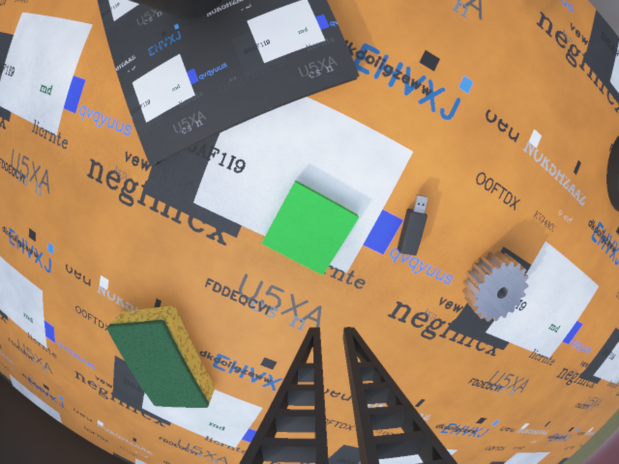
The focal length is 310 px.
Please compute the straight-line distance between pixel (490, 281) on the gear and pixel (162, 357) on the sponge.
283 millimetres
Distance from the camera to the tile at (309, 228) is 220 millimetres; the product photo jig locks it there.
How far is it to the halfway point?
110 millimetres
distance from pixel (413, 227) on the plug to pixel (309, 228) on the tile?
75 millimetres
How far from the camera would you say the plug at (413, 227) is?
215 millimetres
